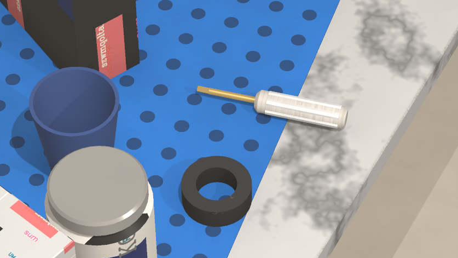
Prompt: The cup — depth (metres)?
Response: 1.53 m.

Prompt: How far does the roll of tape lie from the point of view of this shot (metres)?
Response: 1.49 m.

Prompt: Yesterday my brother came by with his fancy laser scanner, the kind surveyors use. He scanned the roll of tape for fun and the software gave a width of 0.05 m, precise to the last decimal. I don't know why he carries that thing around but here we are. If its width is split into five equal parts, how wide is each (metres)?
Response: 0.01 m.

